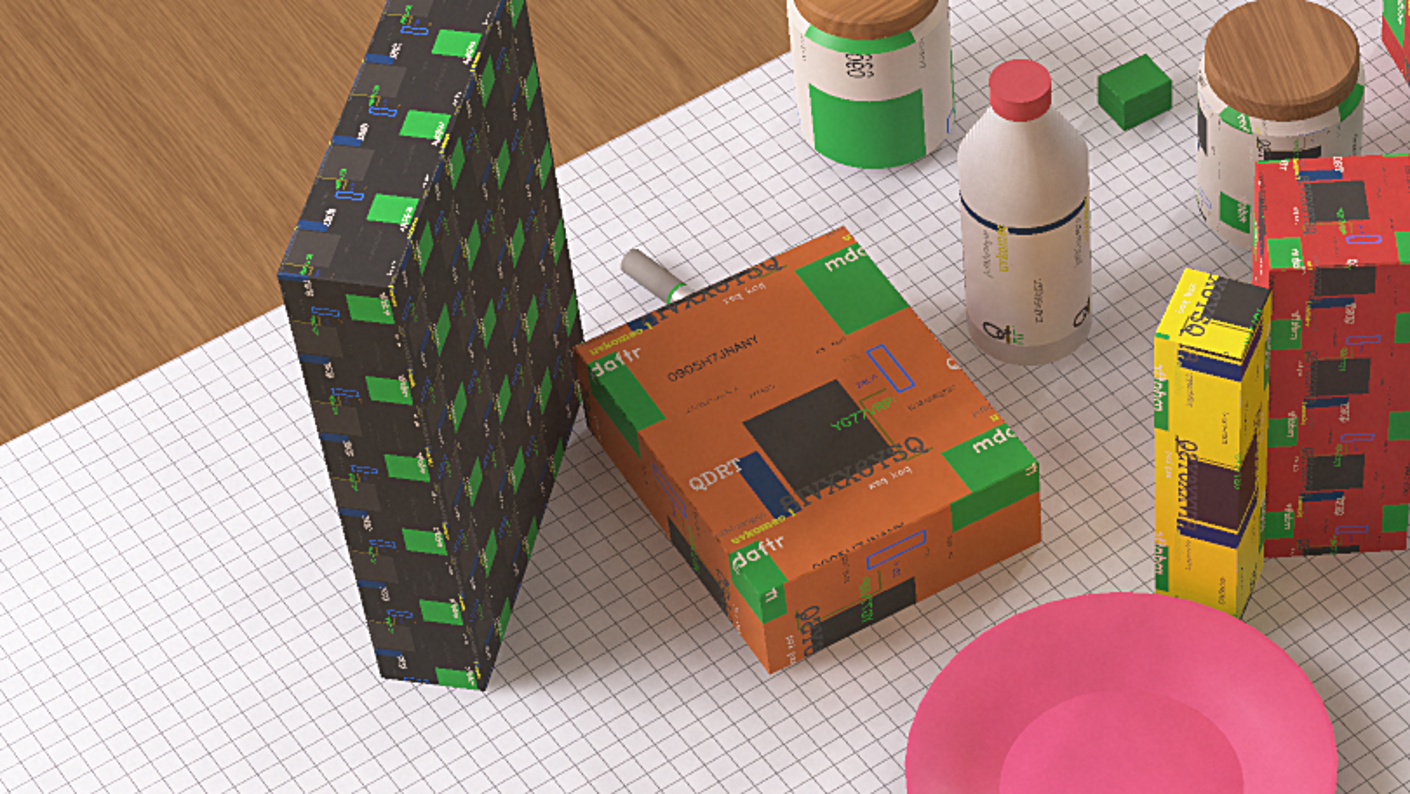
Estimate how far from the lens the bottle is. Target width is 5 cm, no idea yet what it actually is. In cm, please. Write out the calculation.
Physical size ≈ 6.3 cm
Endpoints: (960, 214), (1088, 210)
Size in pixels = √((1088 - 960)² + (214 - 210)²) = 128 px
Focal length ≈ 3960 px
Depth = focal length · physical size / size in pixels = 3960 · 6.3 / 128 = 194.9 cm
